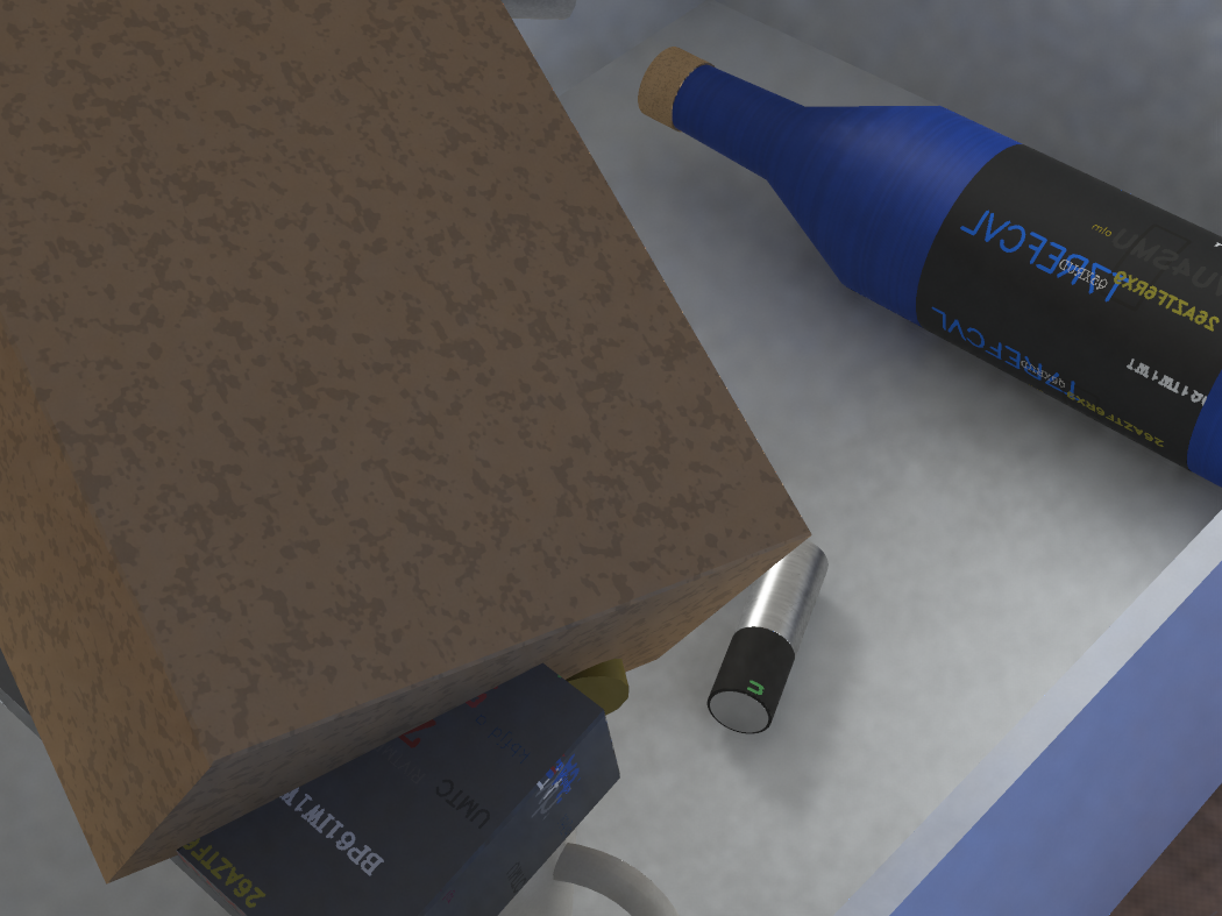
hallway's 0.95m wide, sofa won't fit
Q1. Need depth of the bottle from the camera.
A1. Approx. 0.73m

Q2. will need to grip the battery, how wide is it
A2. Approx. 0.02m

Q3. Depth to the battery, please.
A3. Approx. 0.66m

